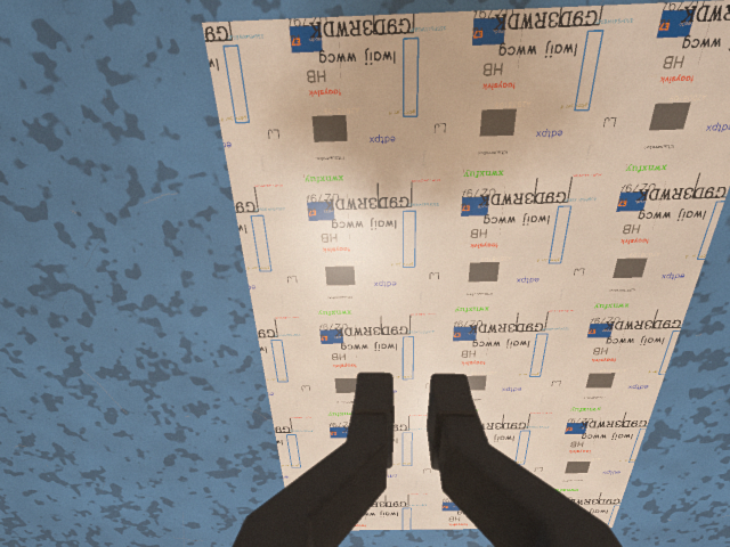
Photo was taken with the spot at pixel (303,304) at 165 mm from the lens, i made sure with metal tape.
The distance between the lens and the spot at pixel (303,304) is 165 mm.
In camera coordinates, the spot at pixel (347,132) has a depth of 137 mm.
